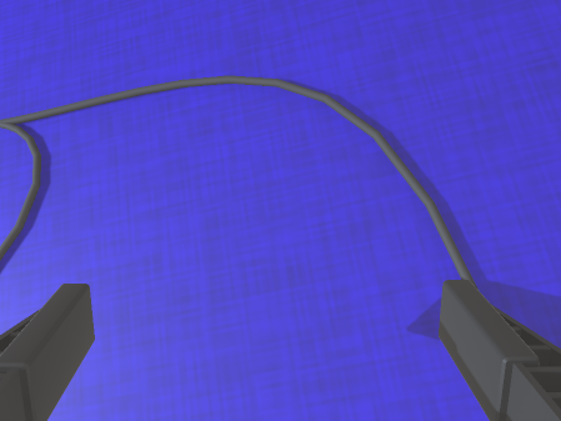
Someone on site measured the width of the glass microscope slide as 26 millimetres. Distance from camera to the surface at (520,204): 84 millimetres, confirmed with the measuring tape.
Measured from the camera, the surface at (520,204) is 84 millimetres away.
